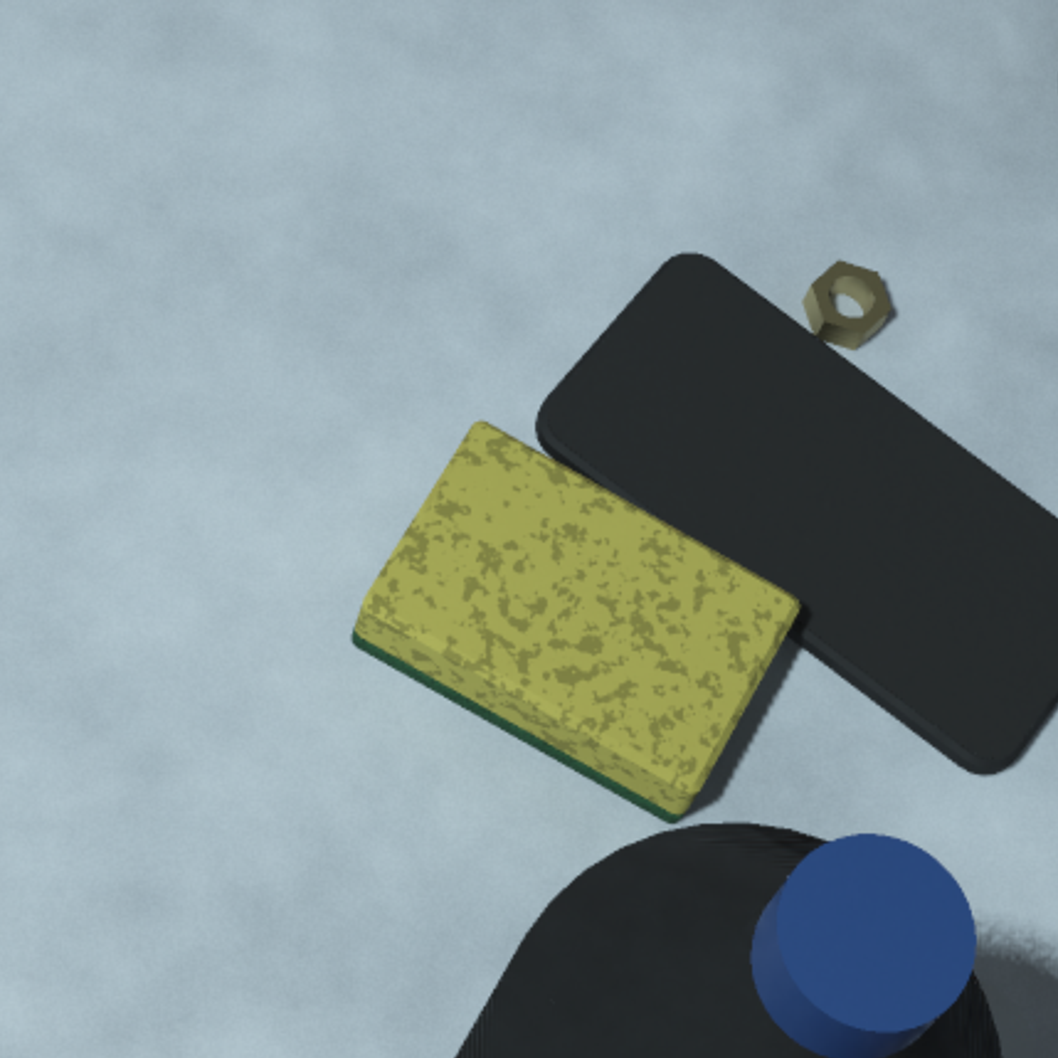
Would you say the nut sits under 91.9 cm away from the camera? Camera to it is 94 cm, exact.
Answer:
No.
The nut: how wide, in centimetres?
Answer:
2.5 cm wide.
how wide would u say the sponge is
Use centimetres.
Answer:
6.7 cm
